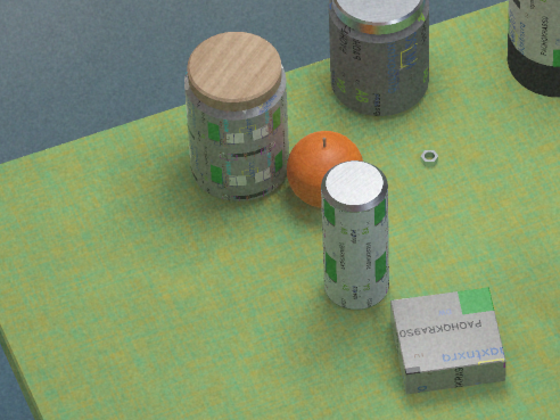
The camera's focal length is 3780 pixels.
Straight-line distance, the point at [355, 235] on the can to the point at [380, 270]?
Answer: 0.06 m.
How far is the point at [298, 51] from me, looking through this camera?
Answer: 3.76 m.
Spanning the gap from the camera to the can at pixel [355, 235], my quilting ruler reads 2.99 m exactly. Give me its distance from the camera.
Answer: 2.99 m.
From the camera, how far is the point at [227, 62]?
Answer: 3.07 m.
